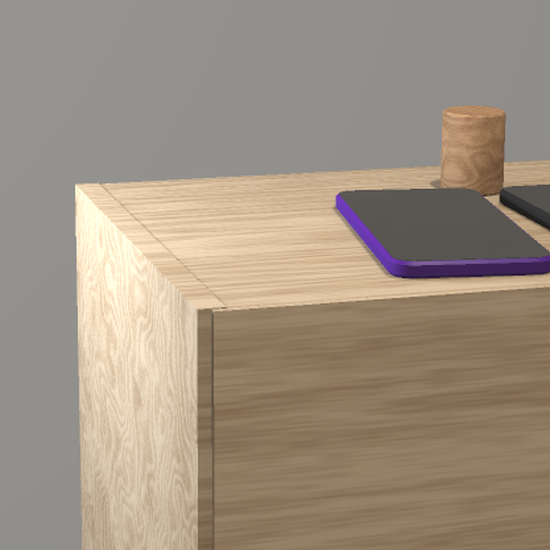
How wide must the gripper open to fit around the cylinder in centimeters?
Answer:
3.4 centimetres
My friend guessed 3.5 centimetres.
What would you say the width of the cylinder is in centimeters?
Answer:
3.4 centimetres
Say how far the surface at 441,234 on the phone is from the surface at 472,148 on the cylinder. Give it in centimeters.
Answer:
12.9 centimetres
